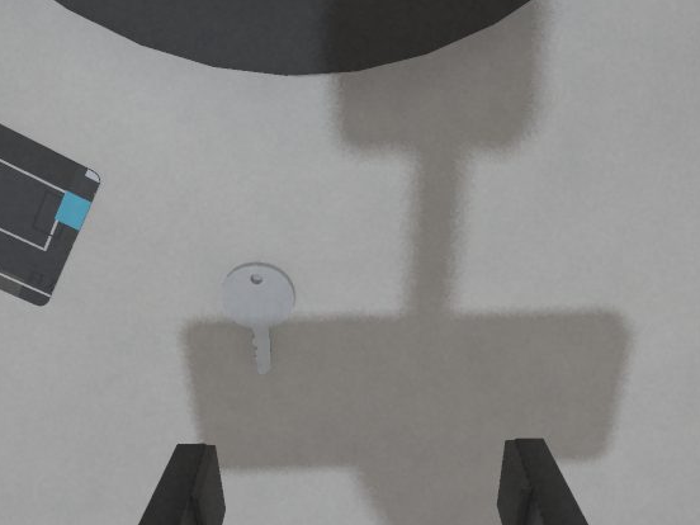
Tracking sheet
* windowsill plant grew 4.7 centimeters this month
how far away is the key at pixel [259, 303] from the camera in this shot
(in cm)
19.6 cm

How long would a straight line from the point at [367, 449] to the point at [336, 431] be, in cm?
1.5 cm

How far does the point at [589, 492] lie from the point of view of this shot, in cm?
24.2 cm

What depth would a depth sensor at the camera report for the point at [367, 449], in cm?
22.9 cm

